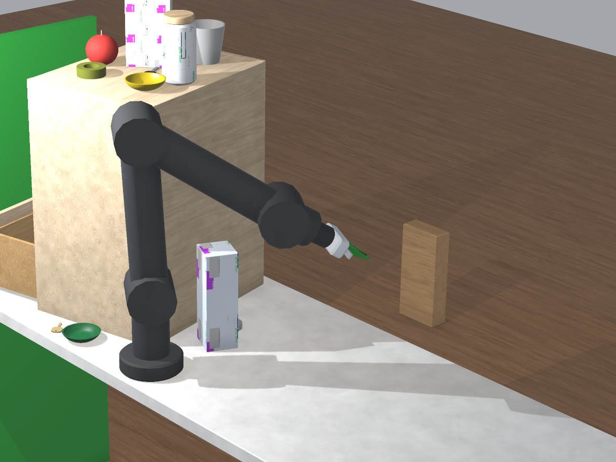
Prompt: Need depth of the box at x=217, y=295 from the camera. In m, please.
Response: 3.41 meters

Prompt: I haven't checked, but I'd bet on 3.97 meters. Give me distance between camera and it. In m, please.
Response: 3.41 meters

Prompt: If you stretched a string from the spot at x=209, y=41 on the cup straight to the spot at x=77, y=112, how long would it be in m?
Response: 0.33 meters

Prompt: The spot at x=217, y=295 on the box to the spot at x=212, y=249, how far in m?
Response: 0.09 meters

